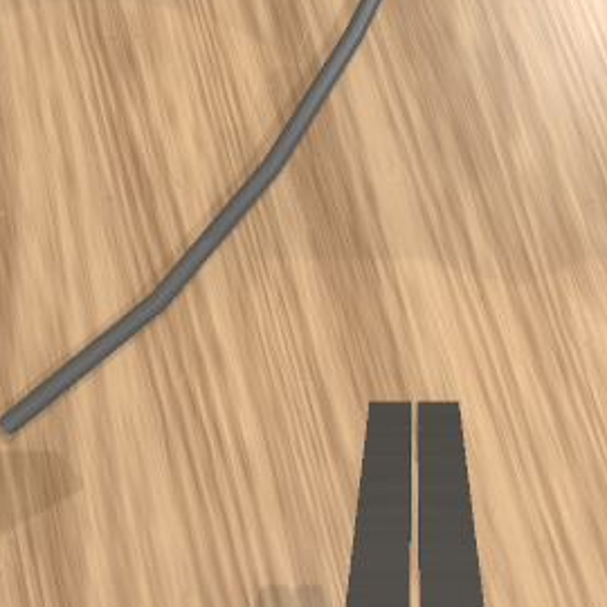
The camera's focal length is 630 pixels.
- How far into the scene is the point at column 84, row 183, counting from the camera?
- about 18.3 cm
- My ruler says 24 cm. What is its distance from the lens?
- 24 cm
